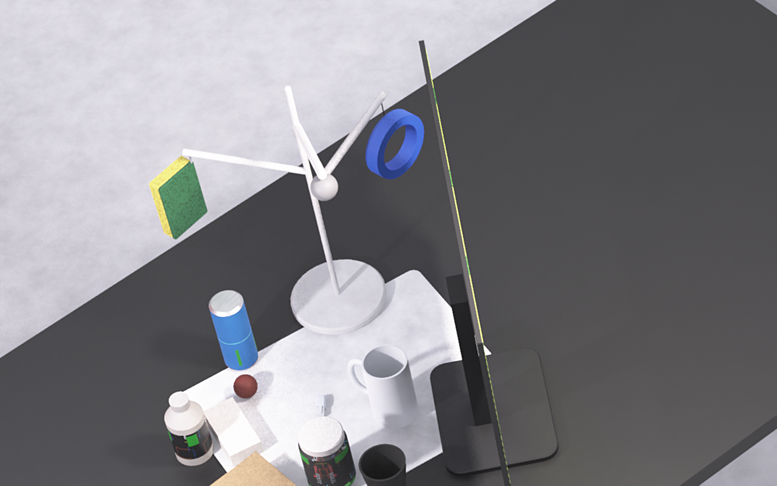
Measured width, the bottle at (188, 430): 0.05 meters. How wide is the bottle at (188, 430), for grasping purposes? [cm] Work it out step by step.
Real size = 5.0 cm (your figure)
There's nothing to calculate: the width is 5.0 cm.
